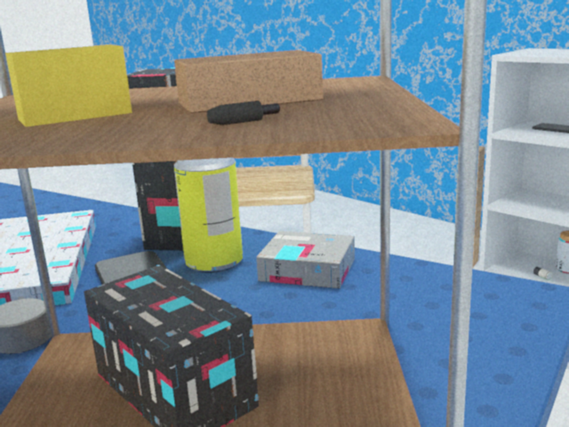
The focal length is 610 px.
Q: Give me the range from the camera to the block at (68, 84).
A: 343 mm
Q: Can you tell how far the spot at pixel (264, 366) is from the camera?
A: 482 mm
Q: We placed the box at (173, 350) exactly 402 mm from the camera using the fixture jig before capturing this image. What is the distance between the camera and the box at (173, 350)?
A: 402 mm
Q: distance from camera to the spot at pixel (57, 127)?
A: 356 mm
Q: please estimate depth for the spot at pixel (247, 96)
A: 387 mm
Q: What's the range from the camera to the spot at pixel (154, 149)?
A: 289 mm
